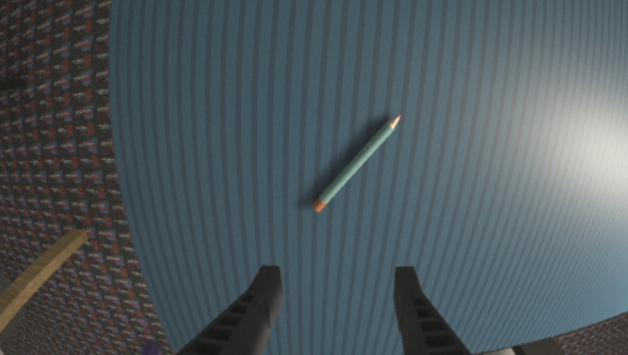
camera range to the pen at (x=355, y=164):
20.9 centimetres.
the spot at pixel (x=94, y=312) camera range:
145 centimetres.
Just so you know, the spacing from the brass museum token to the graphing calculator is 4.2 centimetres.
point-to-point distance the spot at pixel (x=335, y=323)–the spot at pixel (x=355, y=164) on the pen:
16.6 centimetres.
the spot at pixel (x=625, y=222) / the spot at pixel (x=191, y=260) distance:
51.2 centimetres.
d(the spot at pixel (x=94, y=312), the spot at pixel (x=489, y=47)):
224.6 centimetres.
